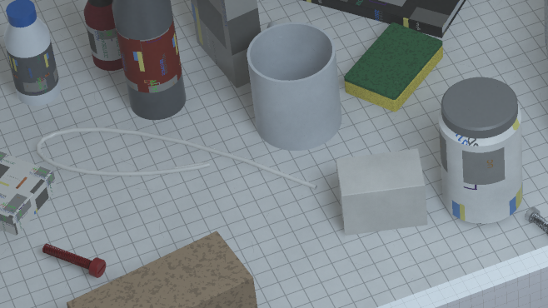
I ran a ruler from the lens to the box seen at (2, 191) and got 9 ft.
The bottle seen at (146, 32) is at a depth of 9 ft.
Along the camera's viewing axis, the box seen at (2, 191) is 9 ft out.
